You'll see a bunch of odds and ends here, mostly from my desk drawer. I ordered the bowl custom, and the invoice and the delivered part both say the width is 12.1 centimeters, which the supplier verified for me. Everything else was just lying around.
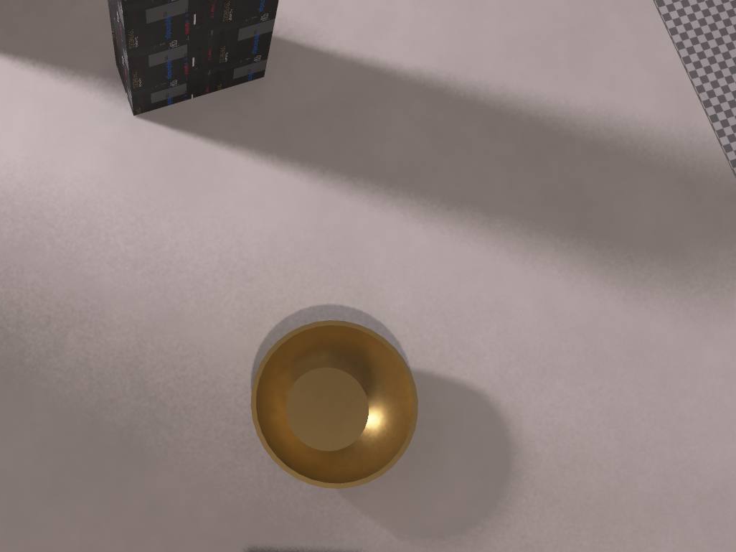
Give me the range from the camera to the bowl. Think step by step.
True size = 12.1 cm (from the question)
Edges: (251, 404), (417, 404)
Size in the image = 417 - 251 = 166 px
Focal length ≈ 1060 px
Depth = focal length * true size / size in the image = 1060 * 12.1 / 166 = 77.3 cm
